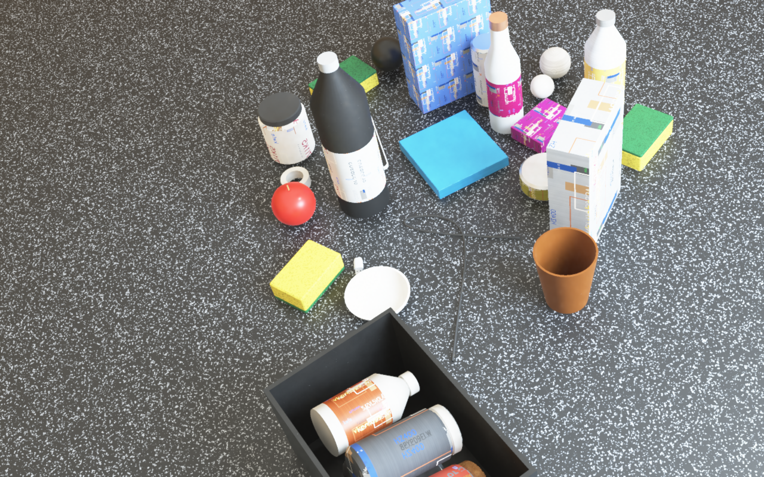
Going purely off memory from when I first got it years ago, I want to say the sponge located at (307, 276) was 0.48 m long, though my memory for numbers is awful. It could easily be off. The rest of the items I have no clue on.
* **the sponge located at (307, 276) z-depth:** 1.47 m
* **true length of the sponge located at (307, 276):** 0.11 m
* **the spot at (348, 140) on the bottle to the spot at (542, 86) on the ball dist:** 0.42 m
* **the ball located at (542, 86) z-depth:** 1.67 m
